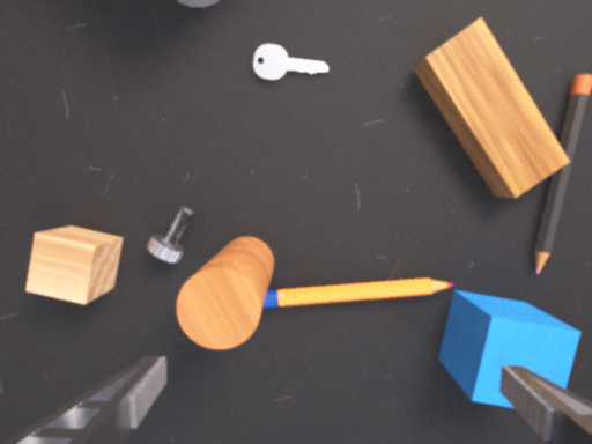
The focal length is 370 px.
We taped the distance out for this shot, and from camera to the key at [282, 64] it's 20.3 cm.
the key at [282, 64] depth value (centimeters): 20.3
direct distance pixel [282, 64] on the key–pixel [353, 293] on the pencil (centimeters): 13.3
